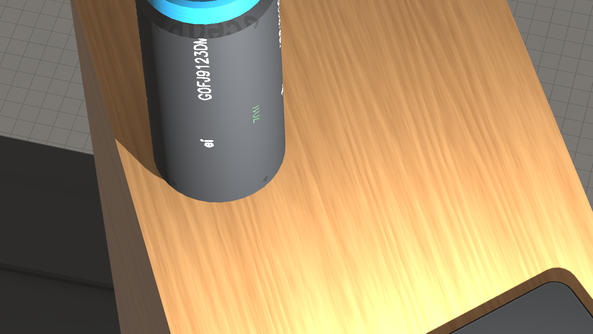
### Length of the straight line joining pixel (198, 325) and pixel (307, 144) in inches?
4.4

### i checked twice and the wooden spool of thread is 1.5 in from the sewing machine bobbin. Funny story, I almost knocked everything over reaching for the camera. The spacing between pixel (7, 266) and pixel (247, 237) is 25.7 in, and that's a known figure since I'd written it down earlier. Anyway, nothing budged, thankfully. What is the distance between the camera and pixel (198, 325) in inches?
46.3

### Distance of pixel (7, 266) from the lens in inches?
72

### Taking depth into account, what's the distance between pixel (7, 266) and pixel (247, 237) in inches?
25.7

